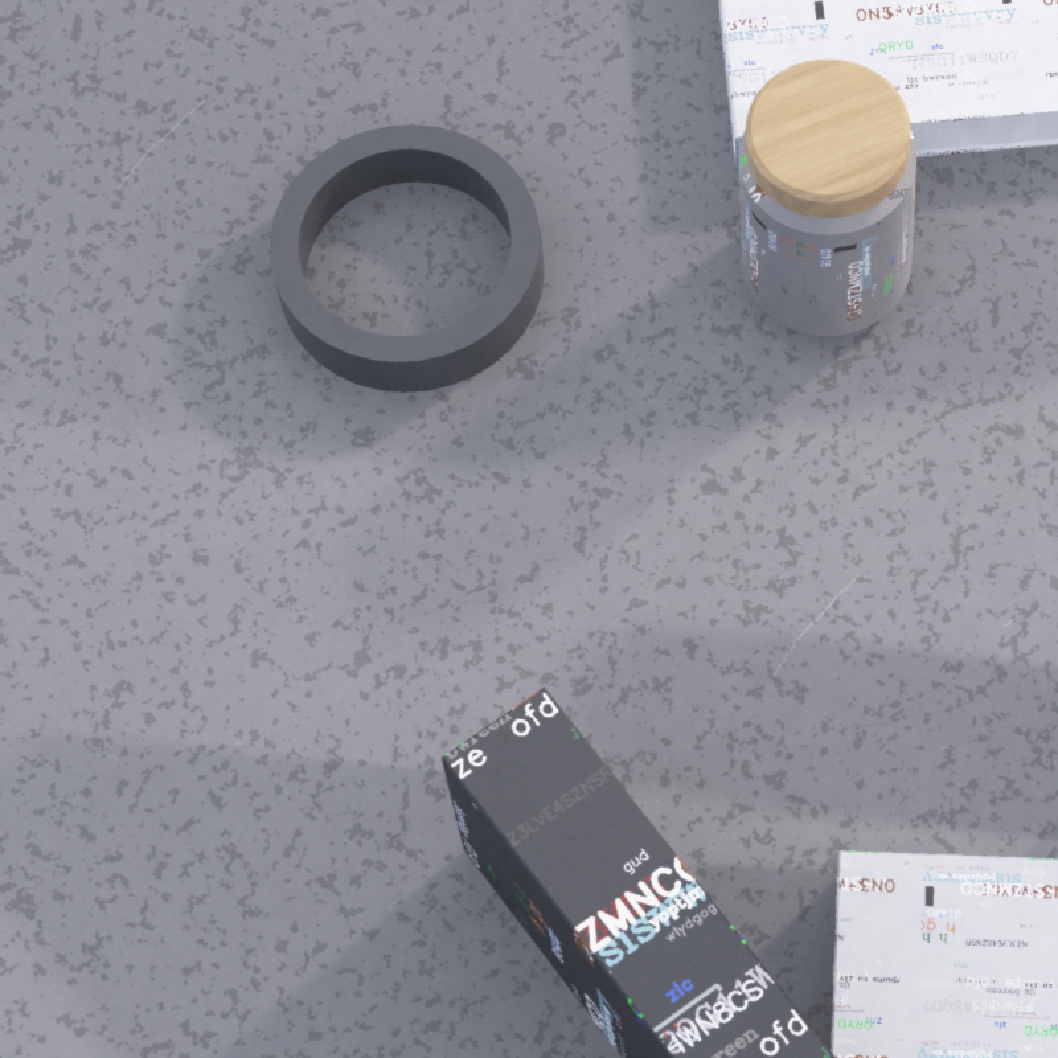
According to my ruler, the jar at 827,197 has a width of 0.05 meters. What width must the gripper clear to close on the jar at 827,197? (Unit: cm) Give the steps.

Physical size ≈ 5.0 cm (given)
There's nothing to calculate: the width is 5.0 cm.
